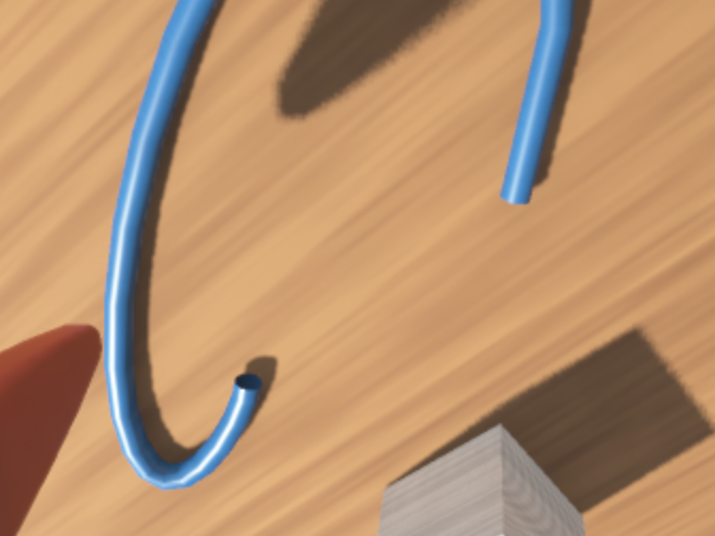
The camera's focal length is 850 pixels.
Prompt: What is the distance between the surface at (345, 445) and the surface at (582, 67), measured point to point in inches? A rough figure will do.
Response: approx. 4 in

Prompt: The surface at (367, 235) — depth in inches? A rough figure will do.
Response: approx. 7 in

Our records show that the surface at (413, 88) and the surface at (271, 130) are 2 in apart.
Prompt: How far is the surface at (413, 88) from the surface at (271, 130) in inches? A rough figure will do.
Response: 2 in

